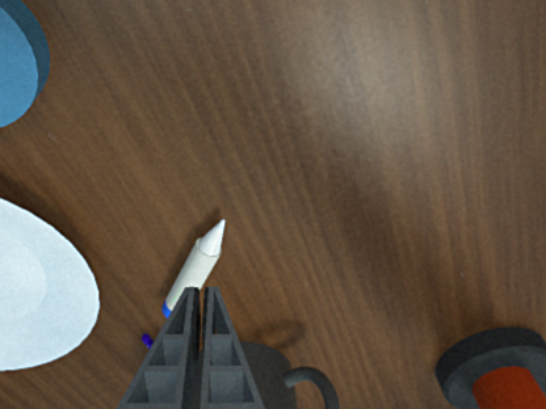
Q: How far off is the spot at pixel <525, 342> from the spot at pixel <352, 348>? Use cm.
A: approx 12.7 centimeters
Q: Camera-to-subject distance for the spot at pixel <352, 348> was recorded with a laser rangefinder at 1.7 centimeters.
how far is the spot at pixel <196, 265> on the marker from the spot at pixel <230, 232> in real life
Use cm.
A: Estimated: 2.9 centimeters.
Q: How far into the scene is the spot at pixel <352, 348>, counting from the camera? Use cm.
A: About 37.6 centimeters, going by the photo. Is 1.7 centimeters a typo?
